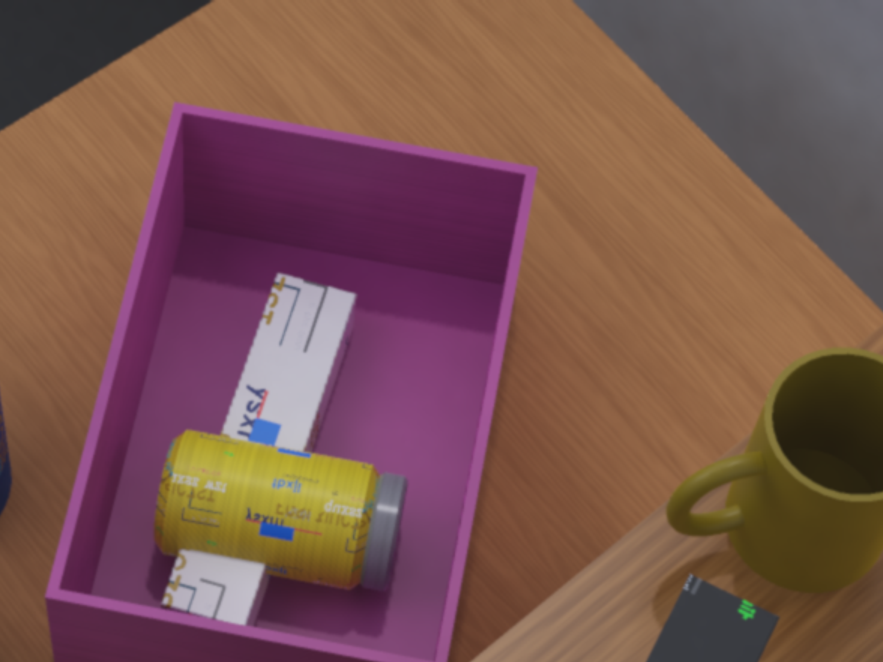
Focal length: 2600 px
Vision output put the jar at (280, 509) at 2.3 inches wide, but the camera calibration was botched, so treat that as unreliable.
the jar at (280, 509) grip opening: 2.6 inches
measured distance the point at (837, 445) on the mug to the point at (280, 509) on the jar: 13.3 inches
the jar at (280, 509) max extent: 5 inches
